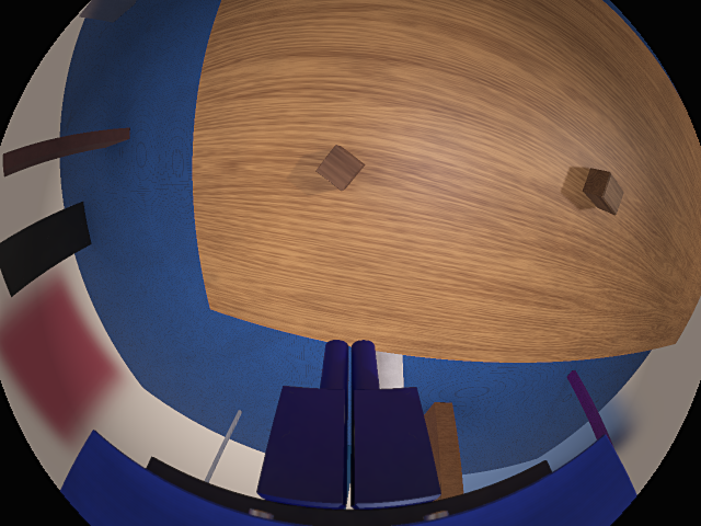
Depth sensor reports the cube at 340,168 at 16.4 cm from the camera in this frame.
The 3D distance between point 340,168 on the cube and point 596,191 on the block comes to 26.2 cm.
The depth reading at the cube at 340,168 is 16.4 cm.
